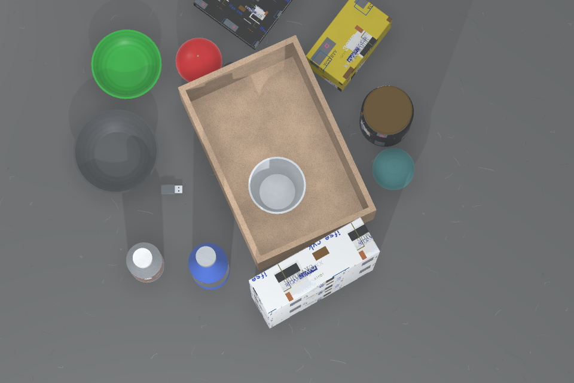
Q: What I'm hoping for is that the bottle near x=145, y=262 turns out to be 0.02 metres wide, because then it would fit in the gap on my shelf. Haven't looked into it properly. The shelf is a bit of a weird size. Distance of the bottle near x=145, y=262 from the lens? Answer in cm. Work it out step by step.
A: True size ≈ 5.4 cm
Endpoints: (129, 270), (161, 254)
Apparent size = √((161 - 129)² + (270 - 254)²) = 36 px
Focal length ≈ 2320 px
Depth = focal length · true size / apparent size = 2320 · 5.4 / 36 = 348.0 cm
